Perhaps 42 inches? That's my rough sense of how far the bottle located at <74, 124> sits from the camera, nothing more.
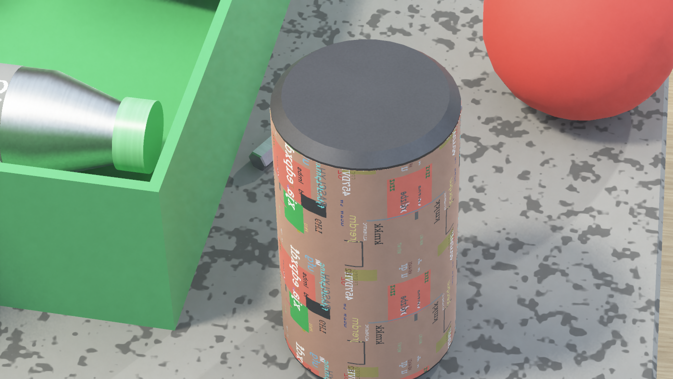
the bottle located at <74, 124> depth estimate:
32 inches.
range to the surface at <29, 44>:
36 inches.
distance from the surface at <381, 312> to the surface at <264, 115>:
7 inches.
